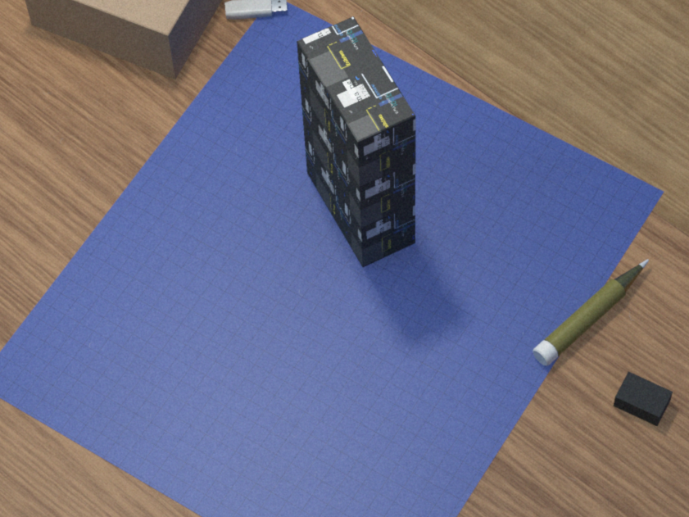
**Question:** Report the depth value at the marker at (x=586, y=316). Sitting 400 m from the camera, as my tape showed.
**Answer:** Roughly 1.57 m. The 400 m figure must have the wrong number or unit.

